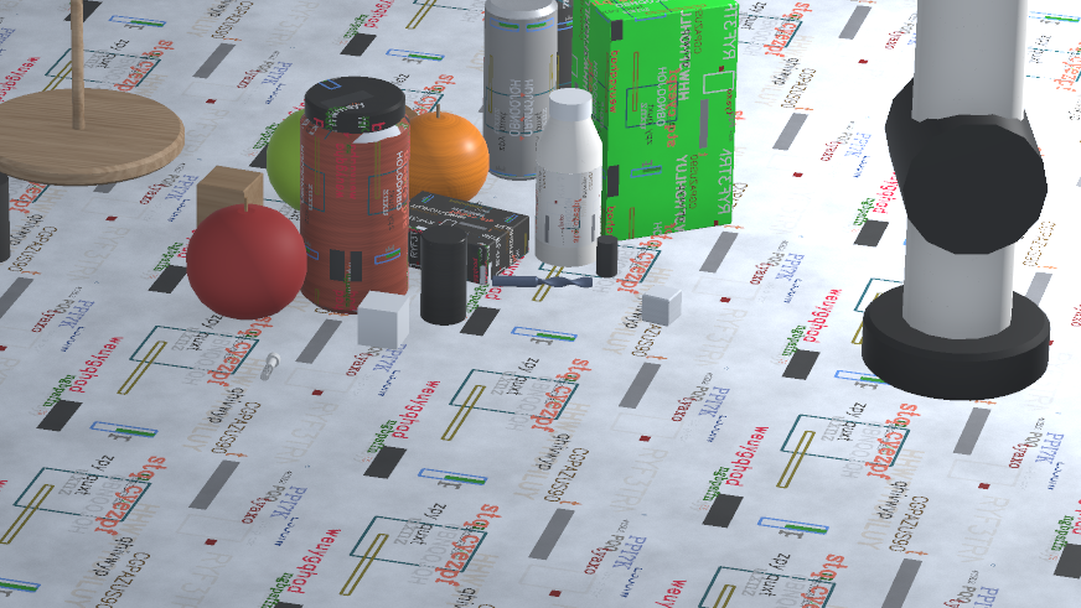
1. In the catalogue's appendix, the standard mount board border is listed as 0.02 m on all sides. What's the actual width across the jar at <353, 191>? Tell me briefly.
0.07 m or so.
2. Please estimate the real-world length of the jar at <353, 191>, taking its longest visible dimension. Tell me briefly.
0.16 m or so.
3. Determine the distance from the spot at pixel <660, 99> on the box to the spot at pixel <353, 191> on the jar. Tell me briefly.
Roughly 0.26 m.
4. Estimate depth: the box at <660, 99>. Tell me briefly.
Roughly 3.87 m.
